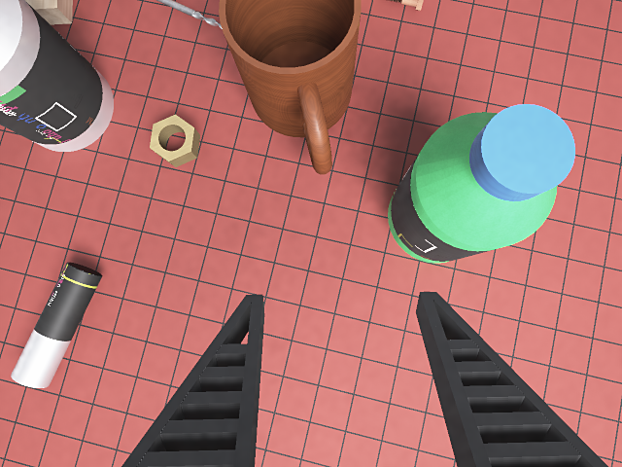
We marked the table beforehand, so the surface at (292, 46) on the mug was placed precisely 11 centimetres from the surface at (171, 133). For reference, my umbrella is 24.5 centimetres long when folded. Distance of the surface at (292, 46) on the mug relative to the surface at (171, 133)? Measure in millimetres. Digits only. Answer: 110
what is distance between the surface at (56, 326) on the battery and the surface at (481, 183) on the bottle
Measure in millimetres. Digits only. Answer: 276
